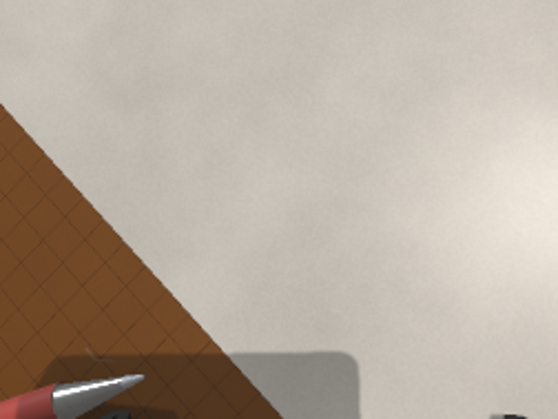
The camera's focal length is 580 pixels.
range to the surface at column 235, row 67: 0.151 m
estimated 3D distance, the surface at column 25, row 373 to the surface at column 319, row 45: 0.114 m
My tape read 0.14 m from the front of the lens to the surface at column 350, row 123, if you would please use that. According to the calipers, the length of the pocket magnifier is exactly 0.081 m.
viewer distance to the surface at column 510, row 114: 0.132 m
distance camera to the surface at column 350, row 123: 0.14 m
